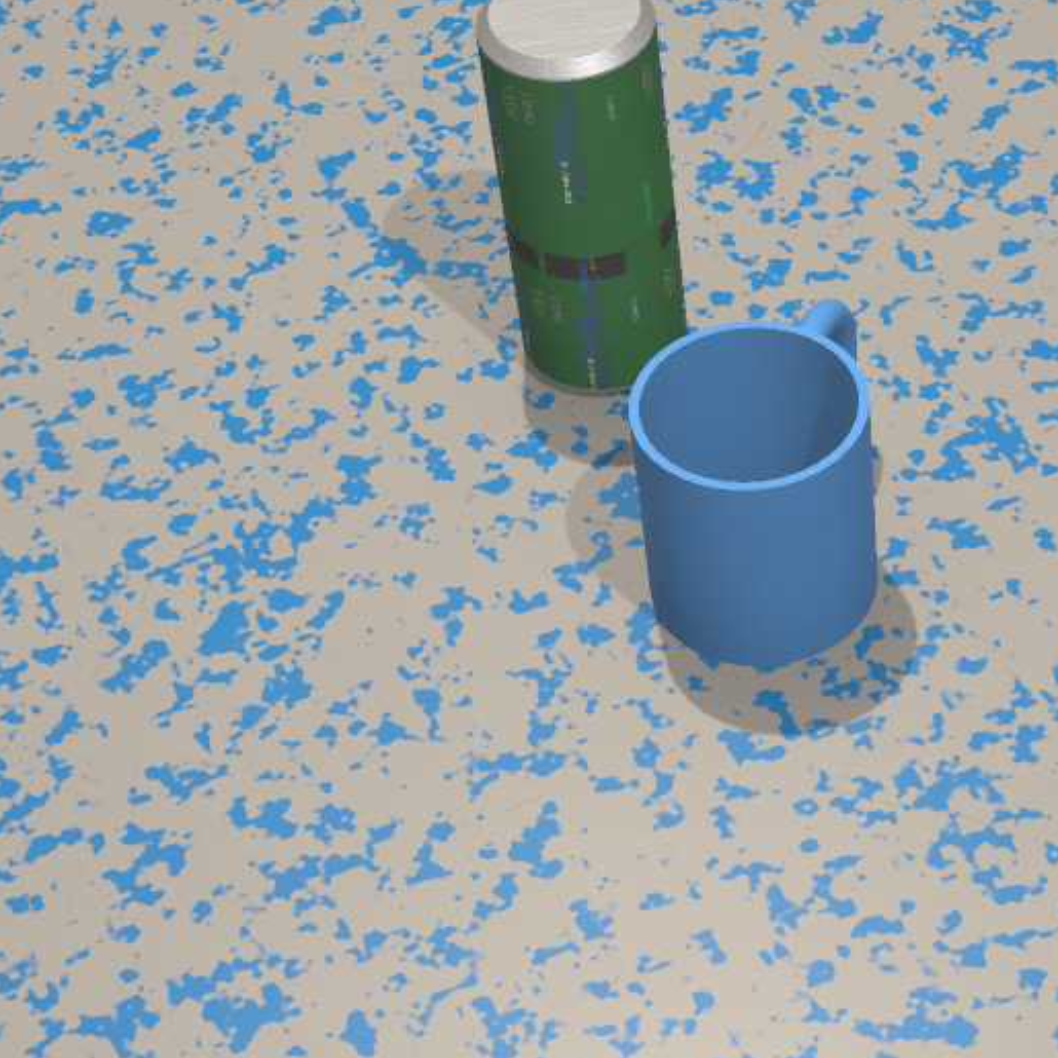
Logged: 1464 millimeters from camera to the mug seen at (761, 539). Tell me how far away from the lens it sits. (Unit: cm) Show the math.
Depth = 146.4 cm (from the question)
Answer: 146.4 cm
